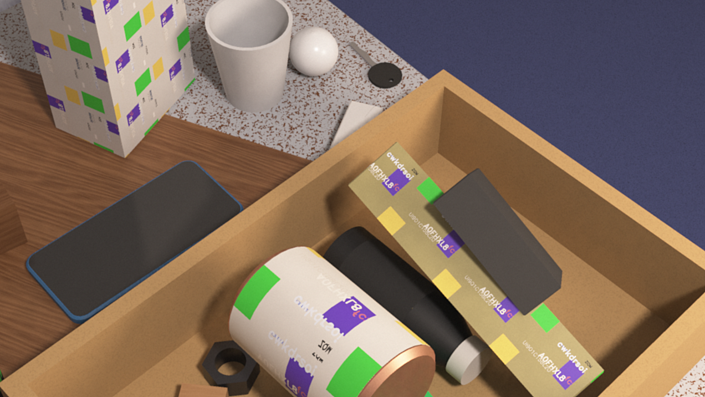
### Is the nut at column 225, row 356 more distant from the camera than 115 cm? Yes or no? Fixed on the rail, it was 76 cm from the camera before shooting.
no

